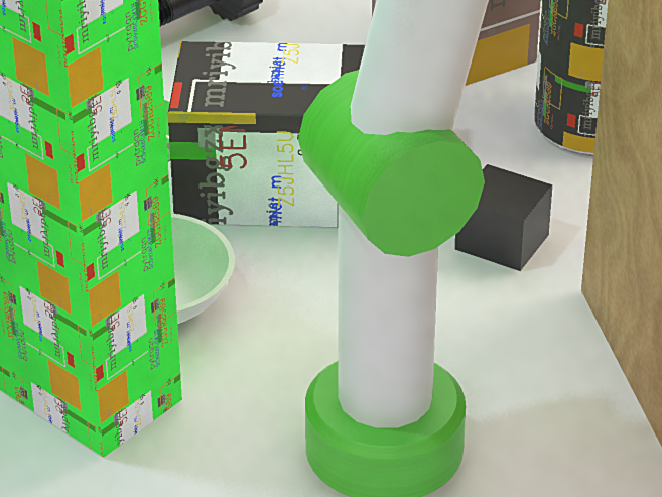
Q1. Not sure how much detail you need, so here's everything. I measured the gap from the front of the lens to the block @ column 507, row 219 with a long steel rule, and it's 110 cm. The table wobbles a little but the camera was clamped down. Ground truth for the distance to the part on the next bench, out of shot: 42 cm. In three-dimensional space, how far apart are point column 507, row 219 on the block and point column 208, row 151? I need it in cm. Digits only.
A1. 16.1

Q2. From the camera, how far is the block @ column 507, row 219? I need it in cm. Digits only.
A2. 110

